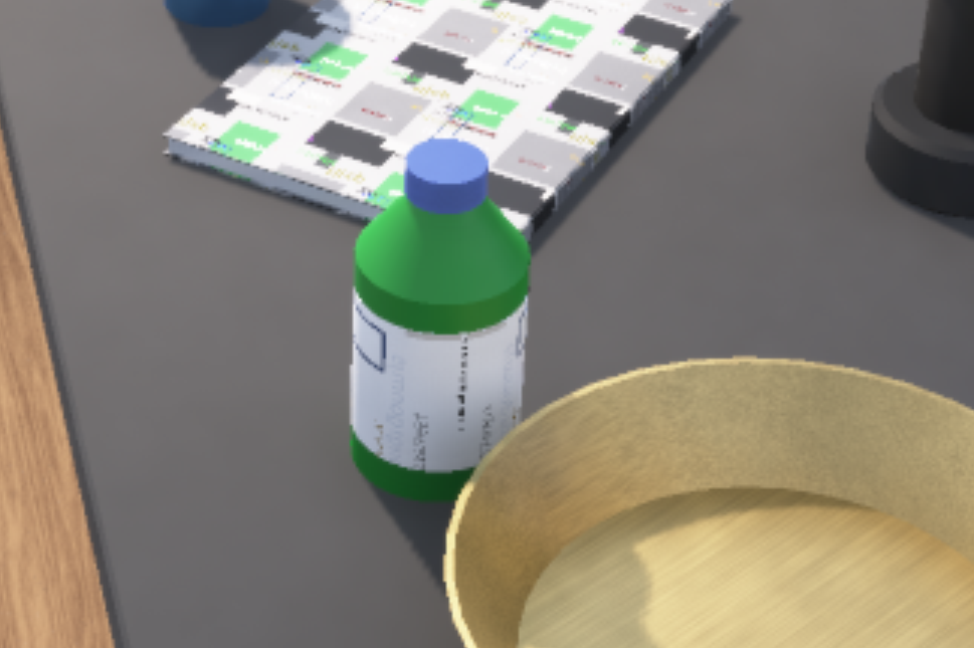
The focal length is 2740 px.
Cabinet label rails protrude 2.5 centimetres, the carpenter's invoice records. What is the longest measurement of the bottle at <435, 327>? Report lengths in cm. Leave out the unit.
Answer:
14
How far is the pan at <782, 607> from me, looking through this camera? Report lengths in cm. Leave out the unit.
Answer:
98
